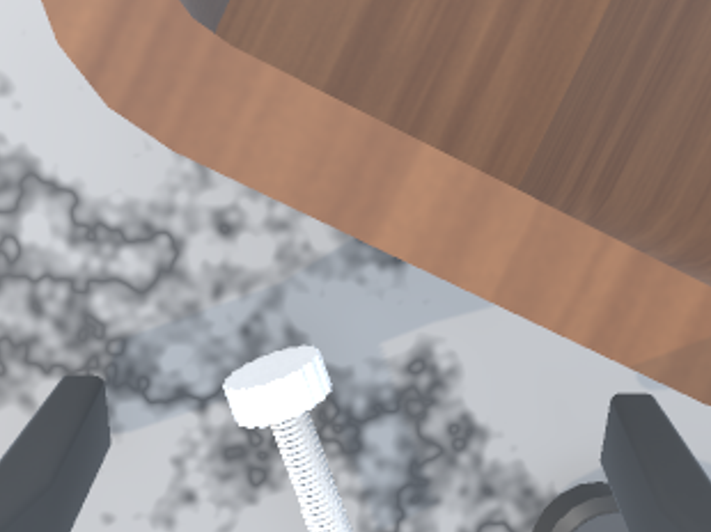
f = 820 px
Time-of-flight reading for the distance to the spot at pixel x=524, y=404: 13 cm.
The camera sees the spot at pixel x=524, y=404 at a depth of 13 cm.
